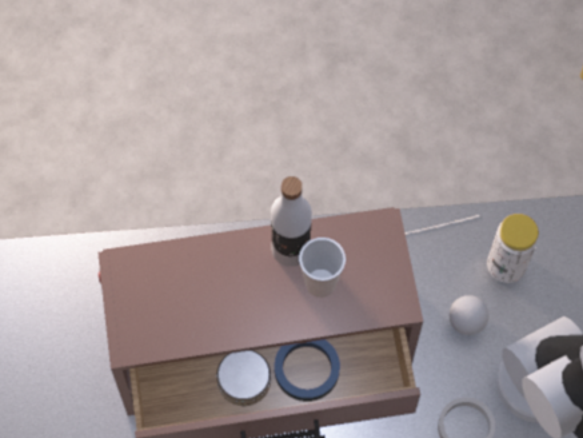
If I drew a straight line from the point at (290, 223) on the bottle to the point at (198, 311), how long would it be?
Approximately 0.22 m

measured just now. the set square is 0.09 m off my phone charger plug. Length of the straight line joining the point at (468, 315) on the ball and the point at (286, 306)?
Approximately 0.36 m

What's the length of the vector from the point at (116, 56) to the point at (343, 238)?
Approximately 1.46 m

